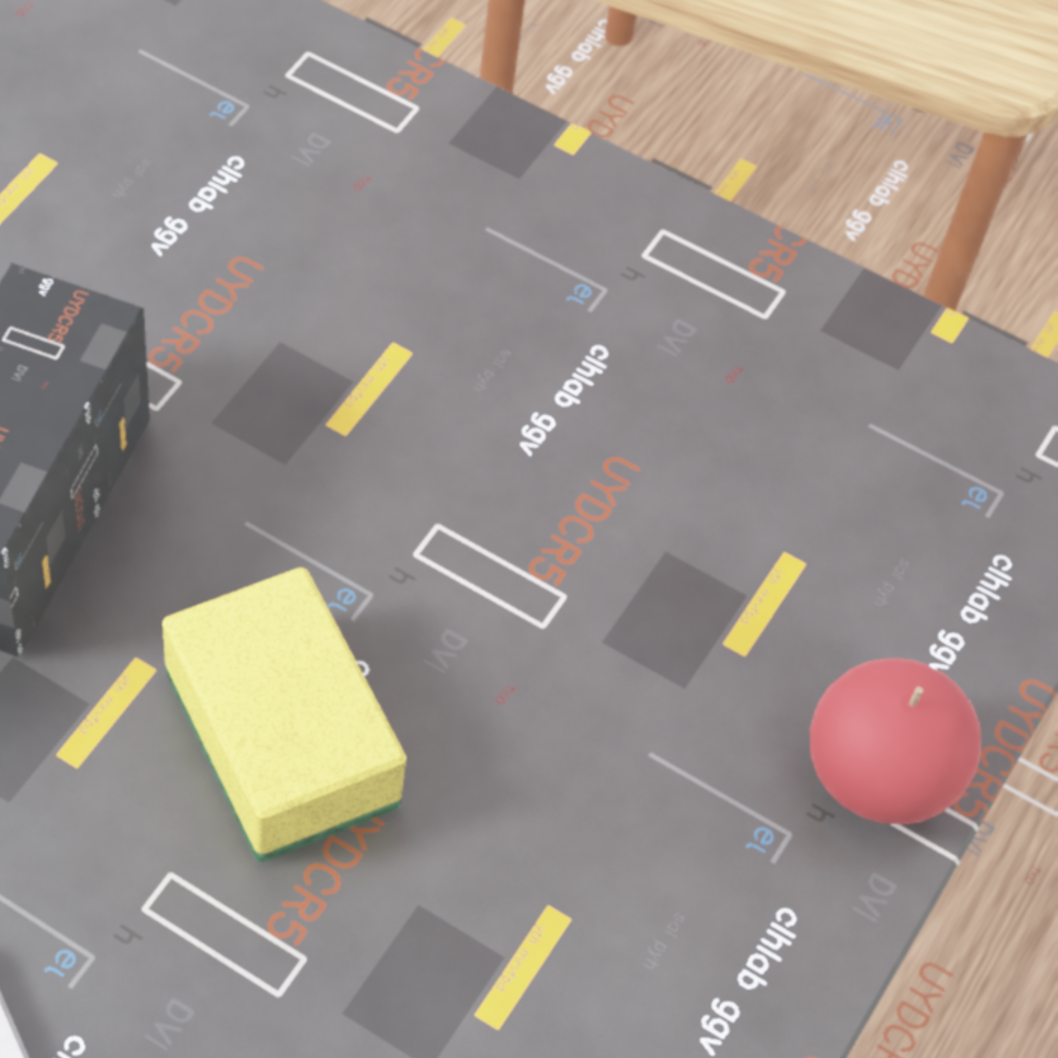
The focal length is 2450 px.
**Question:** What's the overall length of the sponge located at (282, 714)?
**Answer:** 97 mm

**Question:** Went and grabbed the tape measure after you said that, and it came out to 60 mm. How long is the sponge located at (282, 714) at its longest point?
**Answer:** 60 mm

